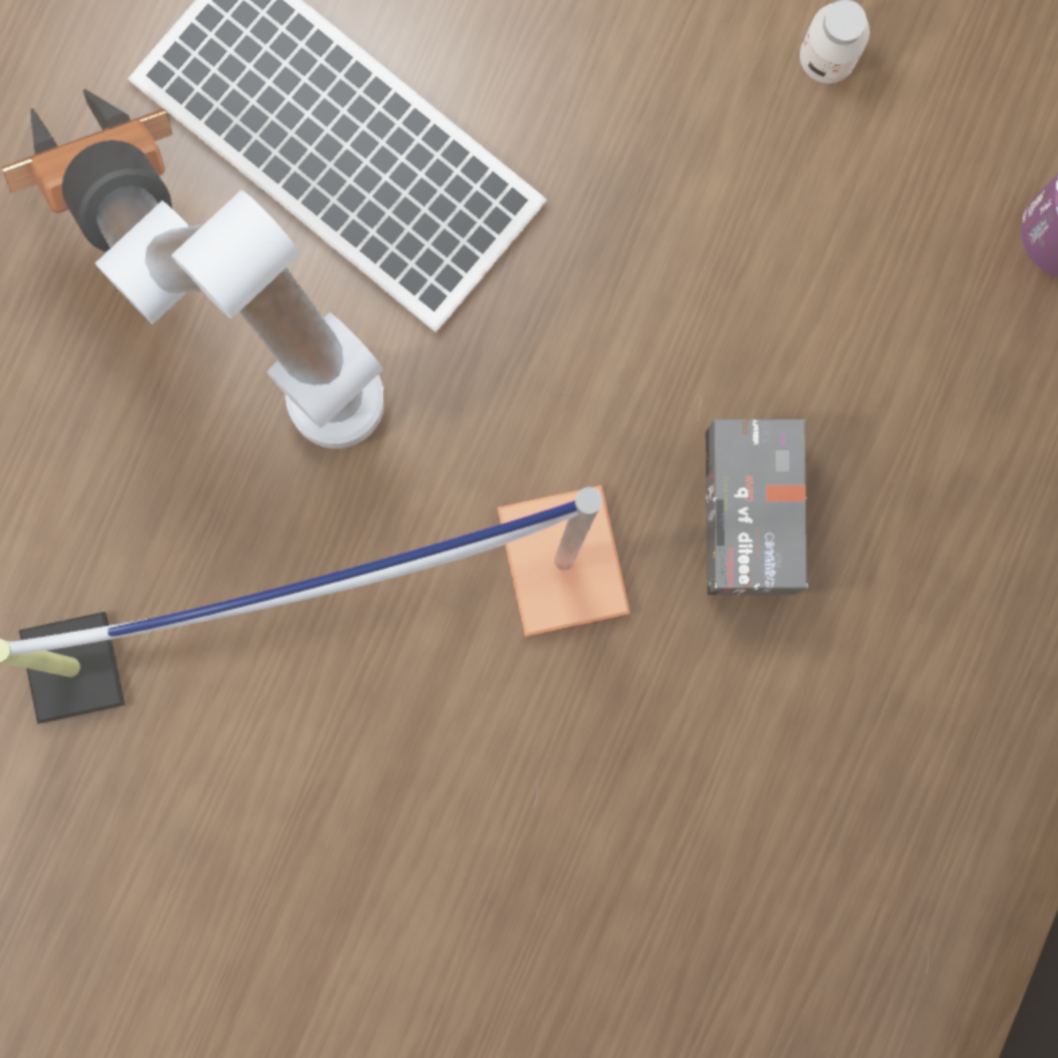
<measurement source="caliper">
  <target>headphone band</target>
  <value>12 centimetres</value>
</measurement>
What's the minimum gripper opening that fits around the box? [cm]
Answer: 7 centimetres
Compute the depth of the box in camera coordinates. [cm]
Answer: 183 centimetres
